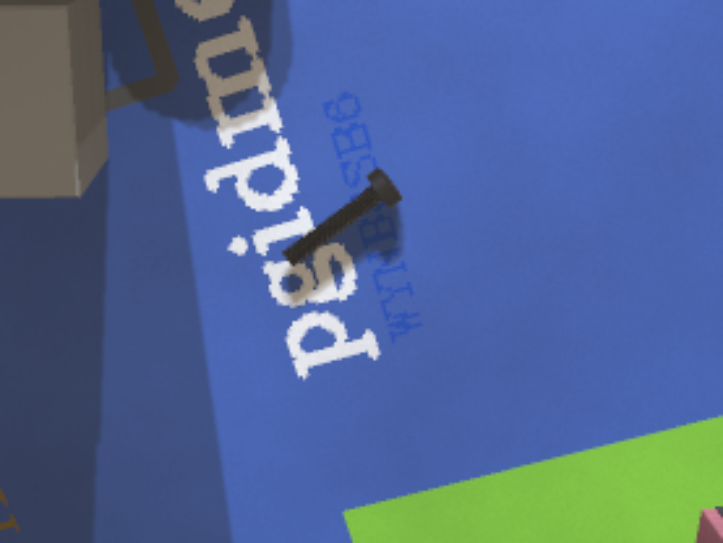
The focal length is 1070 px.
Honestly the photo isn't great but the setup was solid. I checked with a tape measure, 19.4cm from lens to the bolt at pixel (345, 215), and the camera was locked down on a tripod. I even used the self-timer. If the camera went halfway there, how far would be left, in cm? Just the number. 9.7
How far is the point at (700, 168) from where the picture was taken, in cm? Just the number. 20.1
